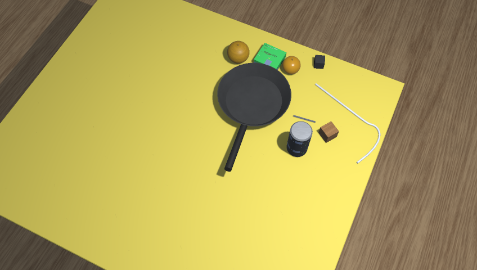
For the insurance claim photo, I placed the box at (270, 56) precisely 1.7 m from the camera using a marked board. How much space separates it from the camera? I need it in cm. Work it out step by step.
Depth ≈ 170.0 cm (given)
No estimate is needed, so the answer is 170.0 cm.
